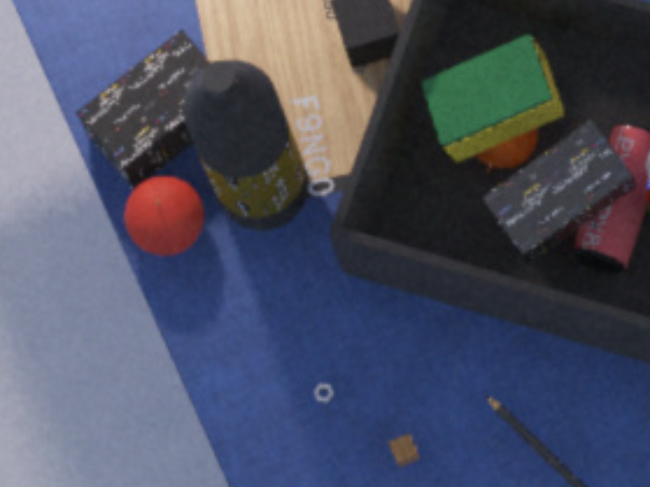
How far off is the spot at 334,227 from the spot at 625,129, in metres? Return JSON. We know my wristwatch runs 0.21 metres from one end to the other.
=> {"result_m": 0.29}
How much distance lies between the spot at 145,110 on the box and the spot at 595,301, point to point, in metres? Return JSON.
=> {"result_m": 0.48}
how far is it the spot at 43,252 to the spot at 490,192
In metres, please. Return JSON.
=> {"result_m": 0.82}
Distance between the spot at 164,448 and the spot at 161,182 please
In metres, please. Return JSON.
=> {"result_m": 0.68}
